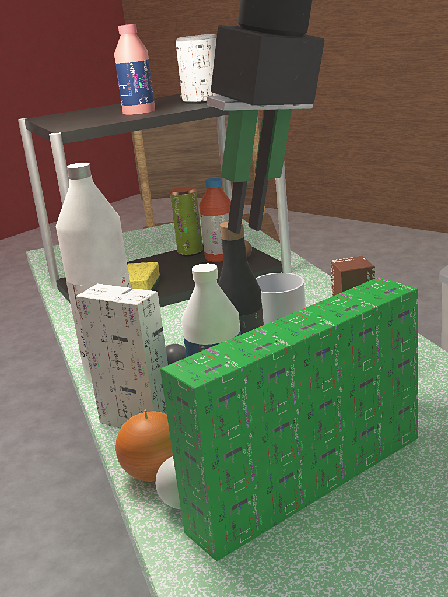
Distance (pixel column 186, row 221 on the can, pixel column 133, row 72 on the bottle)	341 mm.
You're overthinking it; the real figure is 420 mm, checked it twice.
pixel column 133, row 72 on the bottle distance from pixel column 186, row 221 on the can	420 mm.
